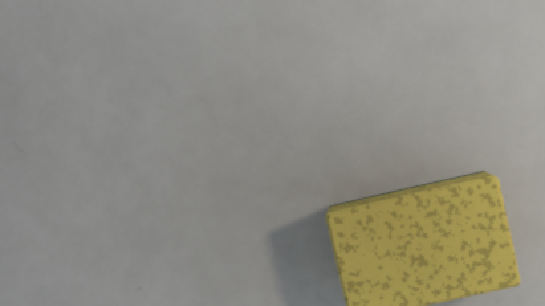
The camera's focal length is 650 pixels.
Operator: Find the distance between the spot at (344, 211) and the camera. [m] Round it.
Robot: 0.39
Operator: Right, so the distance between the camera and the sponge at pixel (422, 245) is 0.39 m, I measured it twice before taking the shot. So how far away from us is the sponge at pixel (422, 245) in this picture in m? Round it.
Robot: 0.39
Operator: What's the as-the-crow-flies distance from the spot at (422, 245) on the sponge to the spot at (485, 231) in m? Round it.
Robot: 0.04
